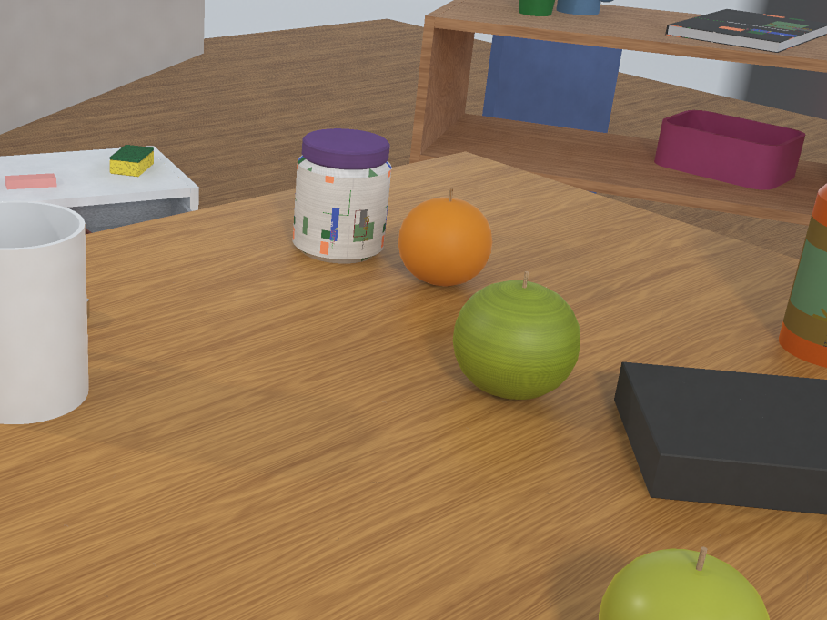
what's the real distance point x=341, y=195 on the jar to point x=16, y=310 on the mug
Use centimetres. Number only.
33.8
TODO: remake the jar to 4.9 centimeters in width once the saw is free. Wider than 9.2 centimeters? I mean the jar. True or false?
false
